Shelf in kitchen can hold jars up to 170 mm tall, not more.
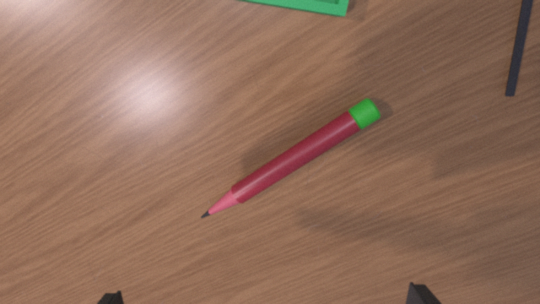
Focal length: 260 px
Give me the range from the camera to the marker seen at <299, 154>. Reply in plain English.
Approximately 141 mm.
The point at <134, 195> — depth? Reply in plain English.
Depth: 168 mm.
